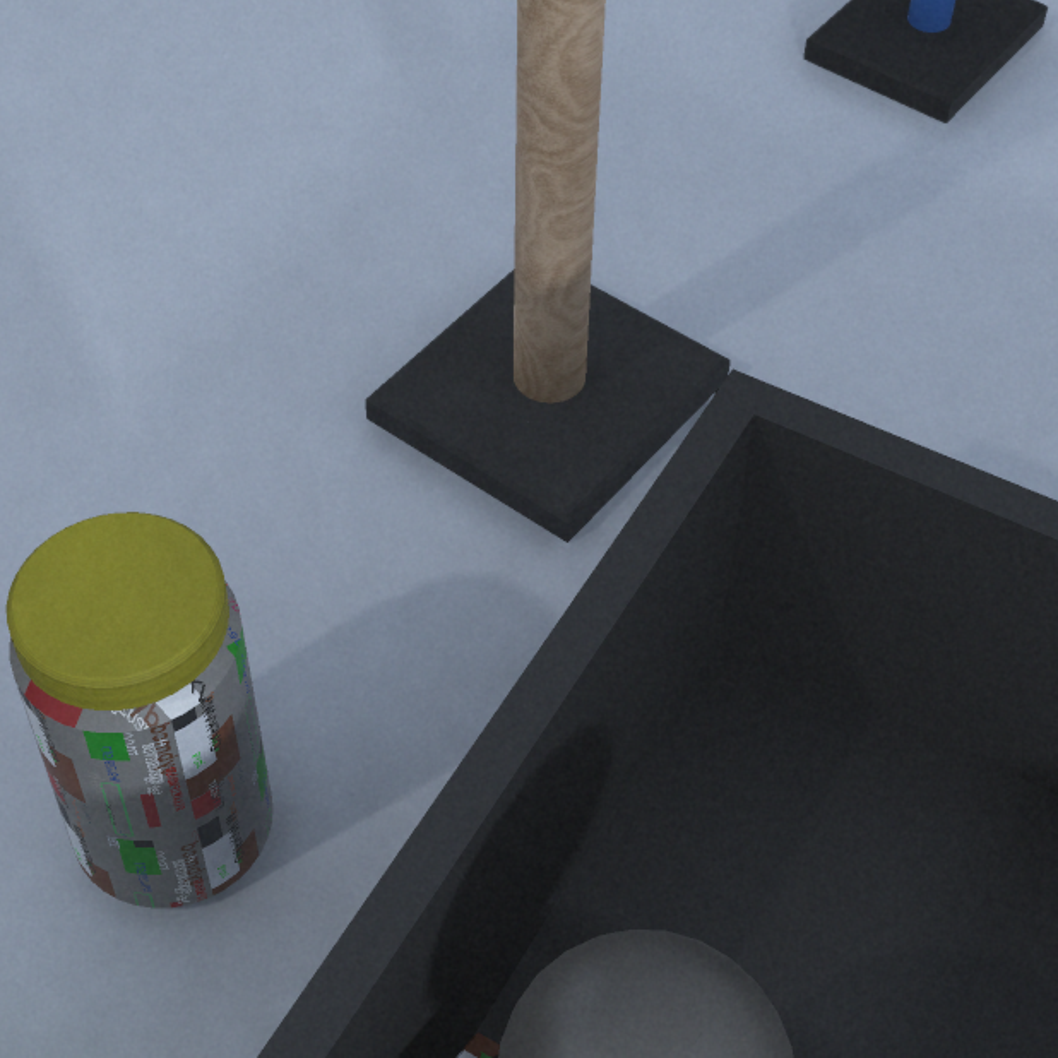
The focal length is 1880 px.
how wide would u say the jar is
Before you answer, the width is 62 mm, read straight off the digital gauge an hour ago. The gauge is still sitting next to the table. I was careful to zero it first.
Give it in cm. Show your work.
Real size ≈ 6.2 cm, as given
No estimate is needed, so the answer is 6.2 cm.
